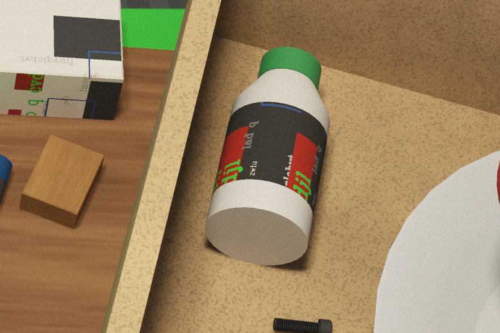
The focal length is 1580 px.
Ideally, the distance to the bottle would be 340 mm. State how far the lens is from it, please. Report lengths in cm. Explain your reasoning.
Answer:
Actual size ≈ 10.7 cm
Opposite edges: (251, 262), (292, 47)
Apparent size = sqrt((292 - 251)^2 + (262 - 47)^2) = 219 px
Distance = focal length * actual size / apparent size = 1580 * 10.7 / 219 = 77.2 cm
